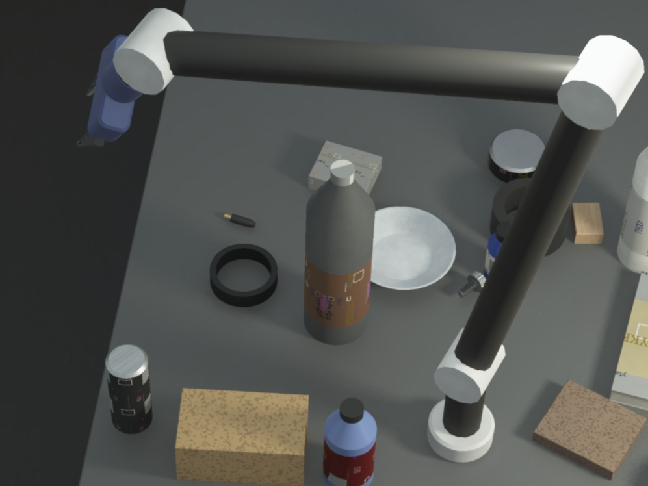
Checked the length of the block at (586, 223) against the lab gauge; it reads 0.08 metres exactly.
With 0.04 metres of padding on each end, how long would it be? 0.16 metres.
